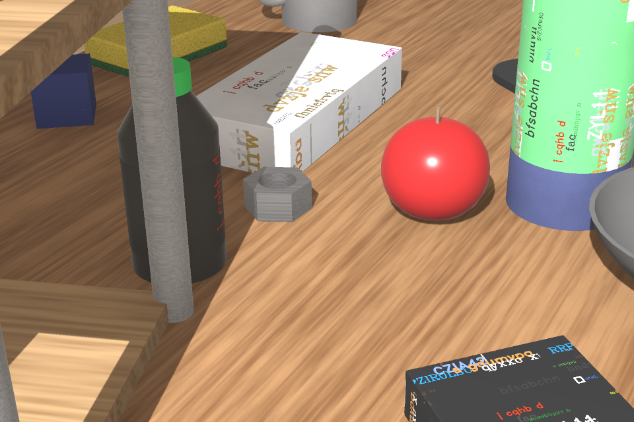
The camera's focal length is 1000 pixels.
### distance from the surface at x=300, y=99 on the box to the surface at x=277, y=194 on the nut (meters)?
0.115 metres

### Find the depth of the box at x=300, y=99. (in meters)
0.72 metres

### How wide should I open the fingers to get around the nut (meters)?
0.043 metres

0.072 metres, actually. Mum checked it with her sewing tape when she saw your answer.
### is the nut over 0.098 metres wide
Nope

